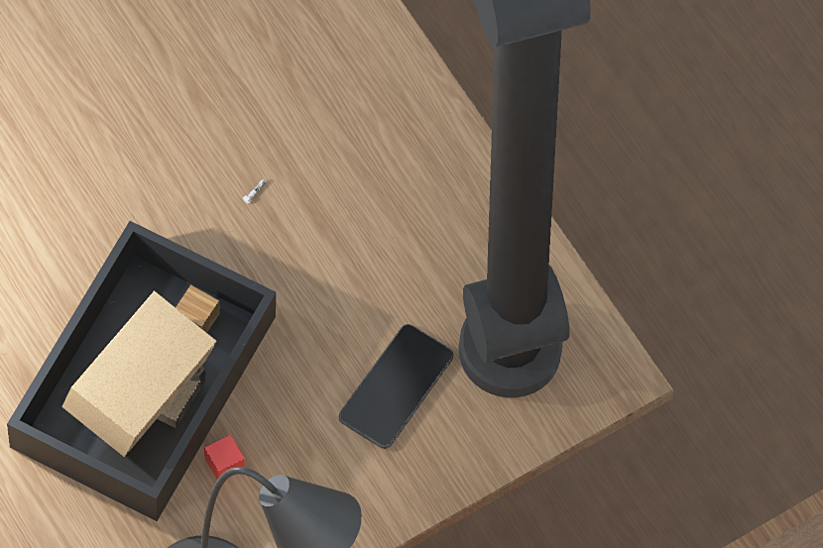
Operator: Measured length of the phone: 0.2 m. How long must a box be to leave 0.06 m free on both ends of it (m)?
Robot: 0.32 m.
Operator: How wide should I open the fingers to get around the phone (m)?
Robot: 0.1 m.
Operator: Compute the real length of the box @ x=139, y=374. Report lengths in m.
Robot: 0.23 m.
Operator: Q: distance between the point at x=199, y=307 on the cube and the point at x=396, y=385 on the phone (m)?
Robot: 0.34 m.
